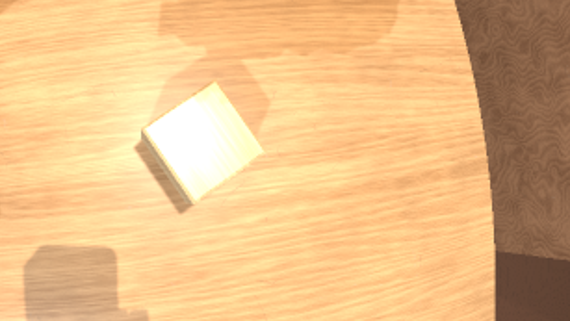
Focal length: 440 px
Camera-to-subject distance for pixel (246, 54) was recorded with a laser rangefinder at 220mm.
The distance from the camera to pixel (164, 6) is 208mm.
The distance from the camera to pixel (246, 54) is 220mm.
